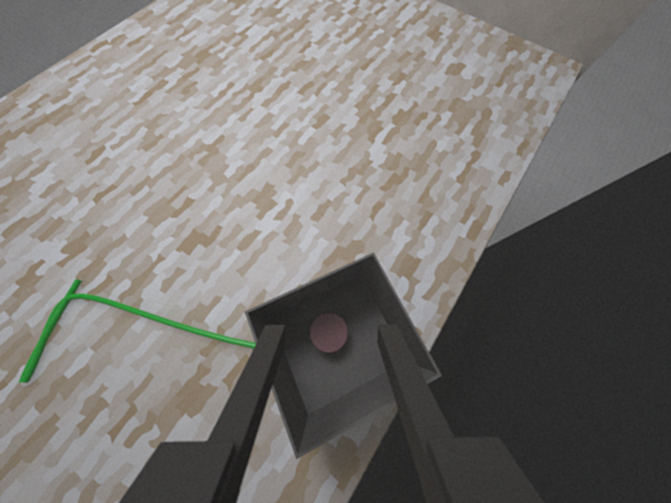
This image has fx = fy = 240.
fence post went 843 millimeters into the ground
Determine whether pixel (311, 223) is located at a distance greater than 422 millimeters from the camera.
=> No.
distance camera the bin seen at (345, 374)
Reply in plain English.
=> The distance from the camera to the bin seen at (345, 374) is 250 millimeters.
